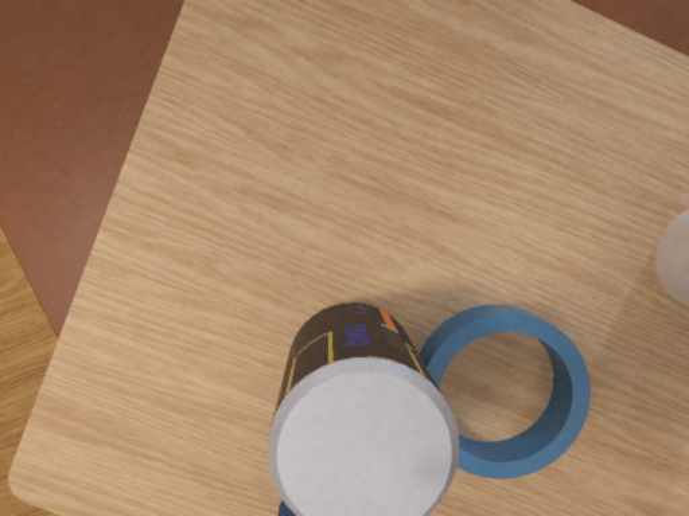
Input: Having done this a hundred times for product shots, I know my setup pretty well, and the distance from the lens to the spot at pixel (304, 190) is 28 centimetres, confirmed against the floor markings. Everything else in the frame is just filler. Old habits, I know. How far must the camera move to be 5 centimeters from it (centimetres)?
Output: 23 centimeters
